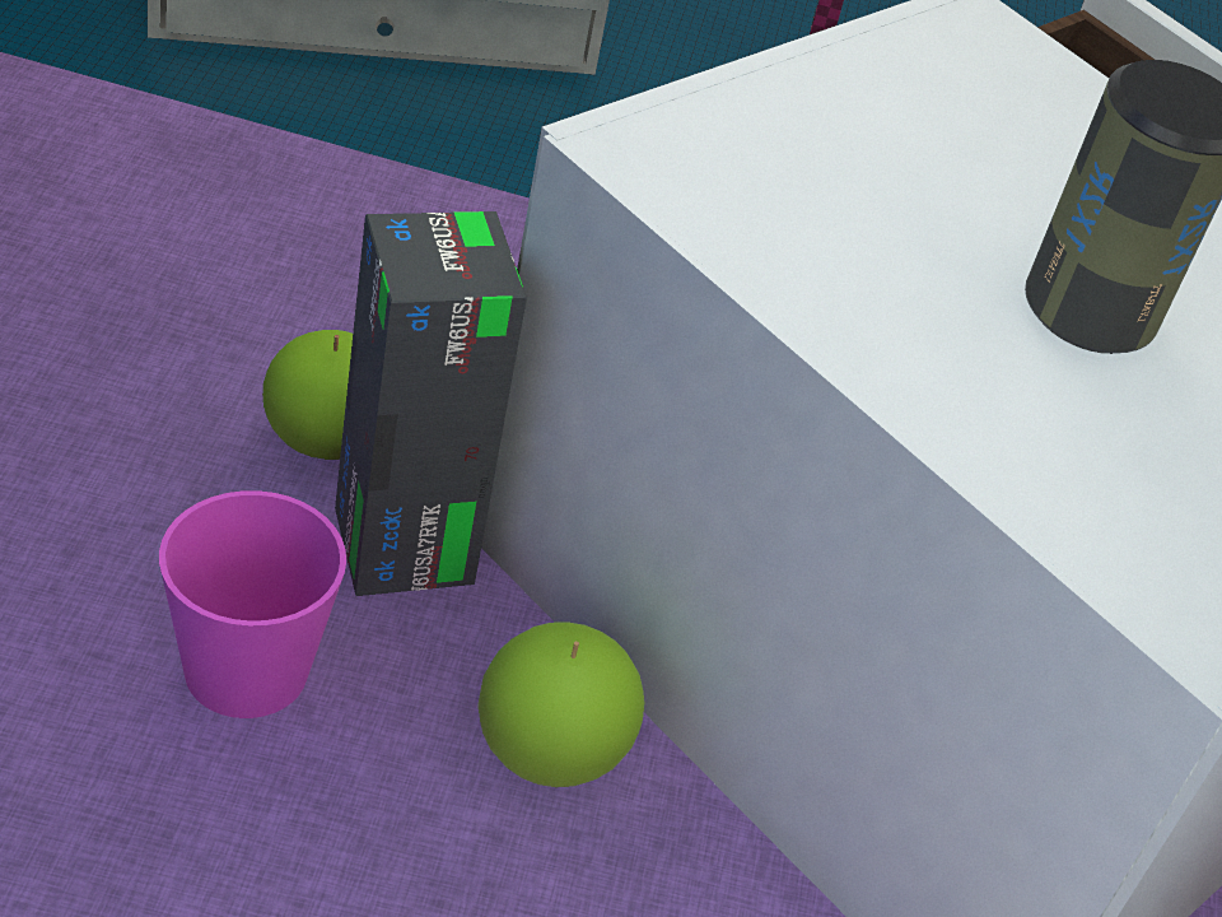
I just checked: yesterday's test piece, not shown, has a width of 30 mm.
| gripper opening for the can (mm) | 64 |
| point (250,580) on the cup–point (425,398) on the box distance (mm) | 140 |
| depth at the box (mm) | 955 |
